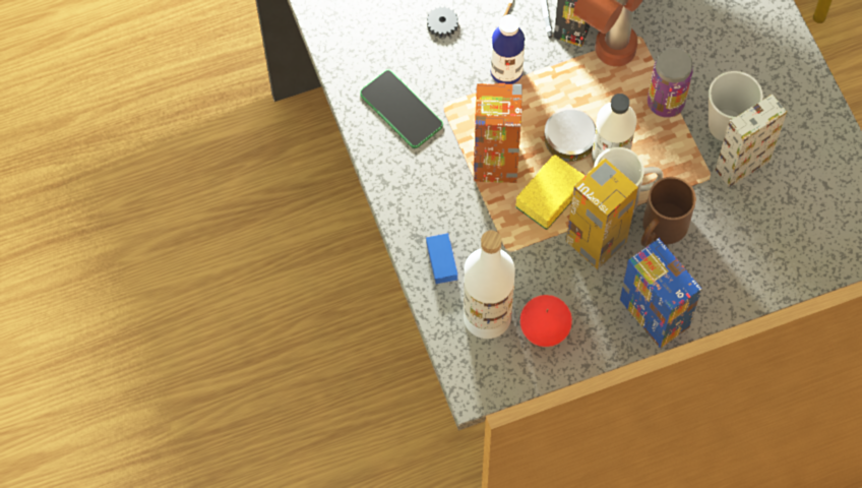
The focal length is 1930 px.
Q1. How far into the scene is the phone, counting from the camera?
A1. It's about 321 centimeters away.

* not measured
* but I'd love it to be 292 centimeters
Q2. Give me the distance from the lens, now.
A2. That's 321 centimeters.

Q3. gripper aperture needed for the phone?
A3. That'd be about 7 centimeters.

